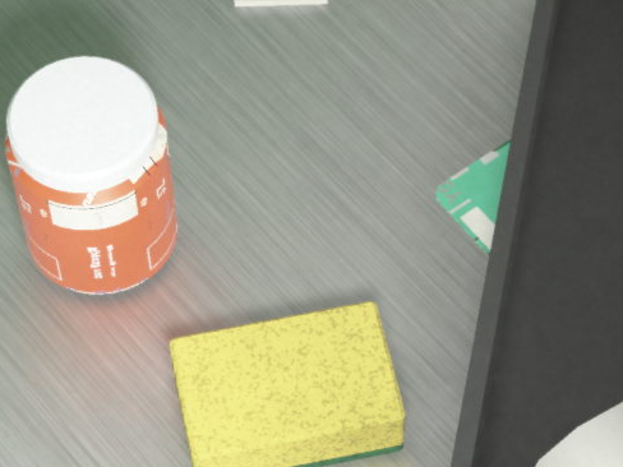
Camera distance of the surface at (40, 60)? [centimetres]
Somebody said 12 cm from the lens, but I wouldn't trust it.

approximately 118.3 cm

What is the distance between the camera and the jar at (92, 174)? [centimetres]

approximately 101.4 cm

